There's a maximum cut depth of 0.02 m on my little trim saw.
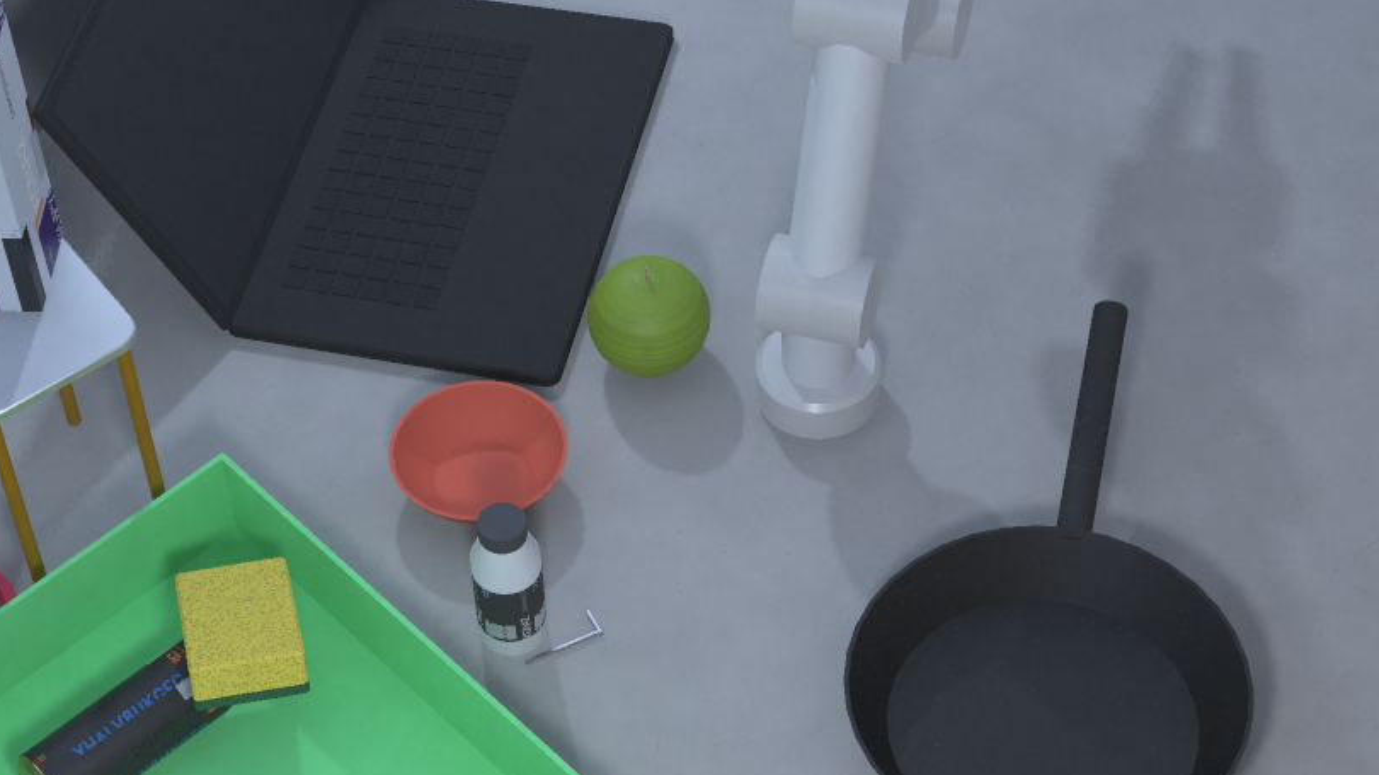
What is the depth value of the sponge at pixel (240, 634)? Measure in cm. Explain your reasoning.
Physical span ≈ 6.9 cm
Edges: (184, 642), (298, 624)
Span in pixels = √((298 − 184)² + (642 − 624)²) = 115 px
Focal length ≈ 3050 px
Distance = focal length × physical span / span in pixels = 3050 × 6.9 / 115 = 183.0 cm
